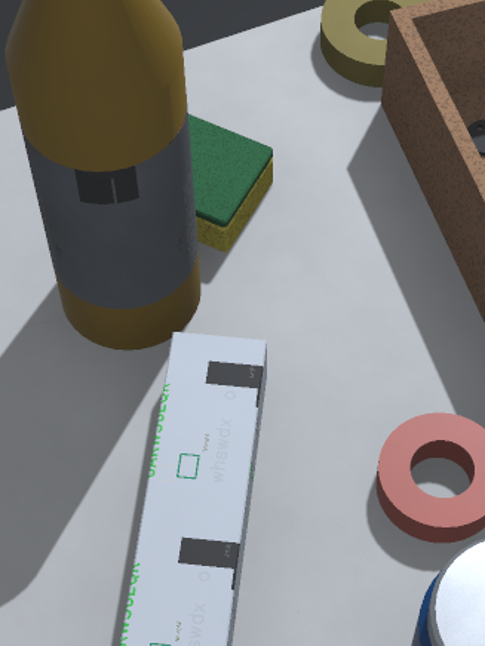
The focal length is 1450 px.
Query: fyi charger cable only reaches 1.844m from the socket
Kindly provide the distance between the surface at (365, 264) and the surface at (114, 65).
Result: ~0.239m
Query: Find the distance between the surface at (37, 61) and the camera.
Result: ~0.606m
